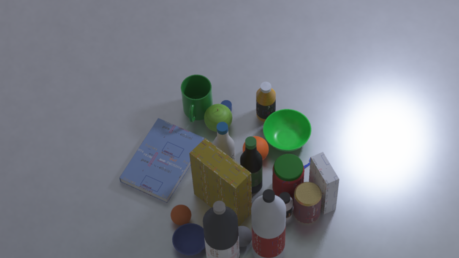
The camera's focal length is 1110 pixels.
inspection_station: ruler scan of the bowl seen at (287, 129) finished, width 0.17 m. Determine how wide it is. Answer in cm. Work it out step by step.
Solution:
Physical size = 17.0 cm (your figure)
There's nothing to calculate: the width is 17.0 cm.
